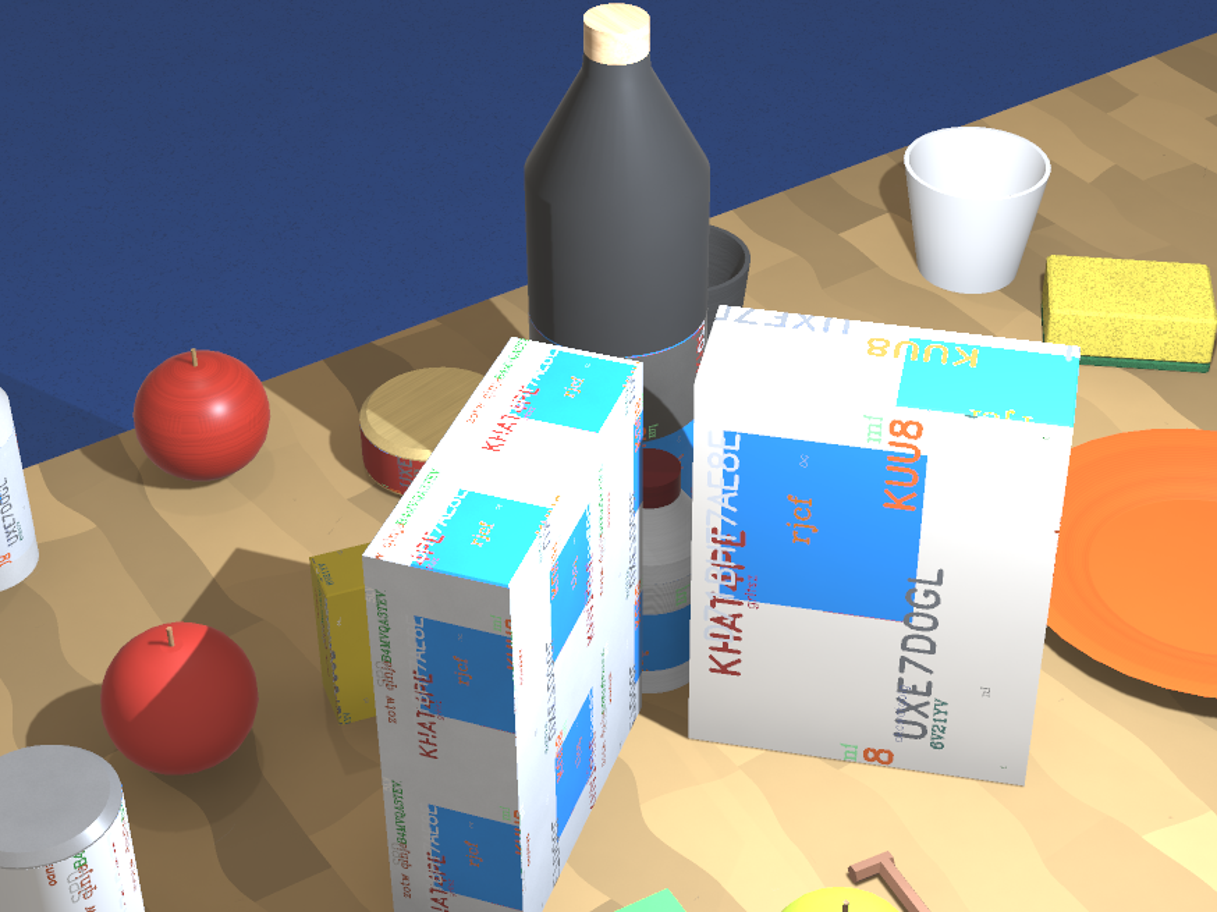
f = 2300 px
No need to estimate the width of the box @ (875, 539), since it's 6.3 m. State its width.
I think there's been a mix-up: it looks like 6.3 in, not 6.3 m.

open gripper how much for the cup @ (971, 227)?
3 in

